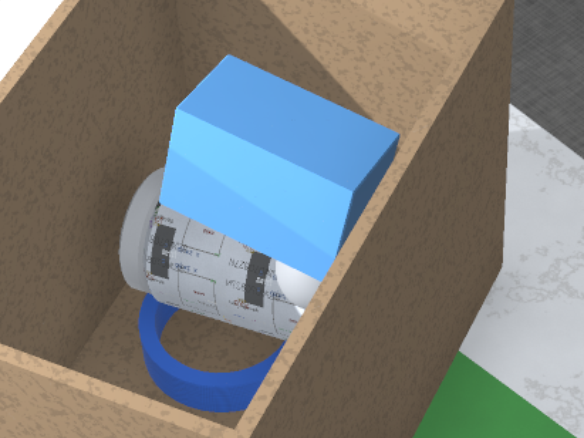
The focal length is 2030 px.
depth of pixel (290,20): 107.9 cm
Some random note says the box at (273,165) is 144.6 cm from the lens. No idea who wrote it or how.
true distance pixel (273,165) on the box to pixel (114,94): 15.8 cm
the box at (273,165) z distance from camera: 94.7 cm
